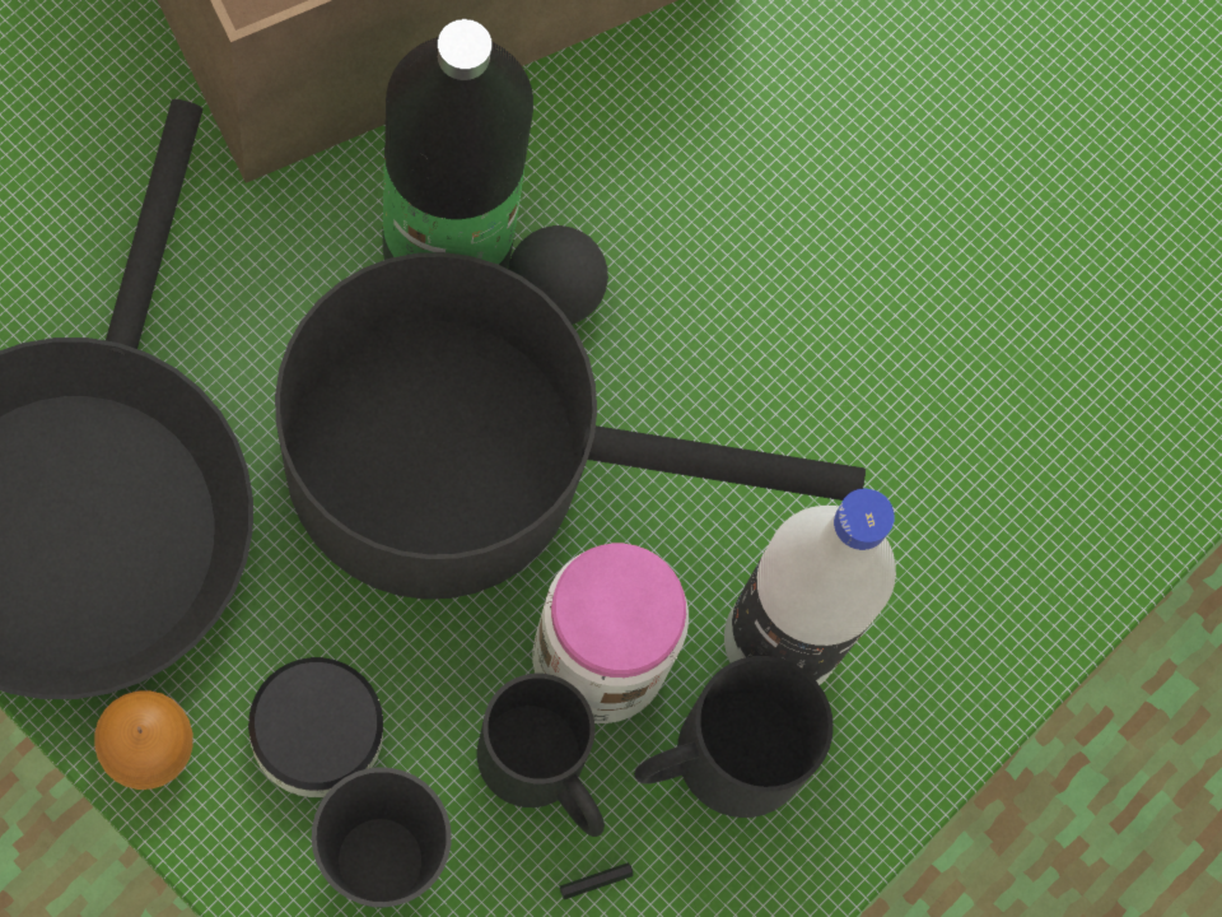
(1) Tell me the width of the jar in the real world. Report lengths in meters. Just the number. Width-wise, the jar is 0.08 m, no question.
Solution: 0.08
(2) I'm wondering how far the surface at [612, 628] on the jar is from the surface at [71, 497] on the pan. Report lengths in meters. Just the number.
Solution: 0.36
